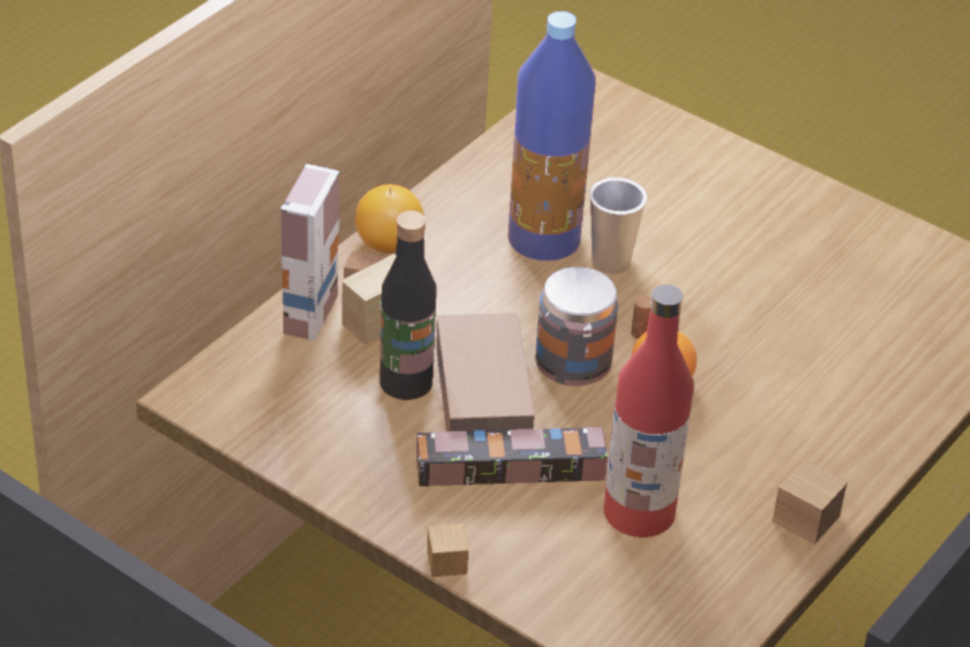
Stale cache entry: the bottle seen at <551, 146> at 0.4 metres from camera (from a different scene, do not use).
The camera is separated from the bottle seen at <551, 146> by 2.62 metres.
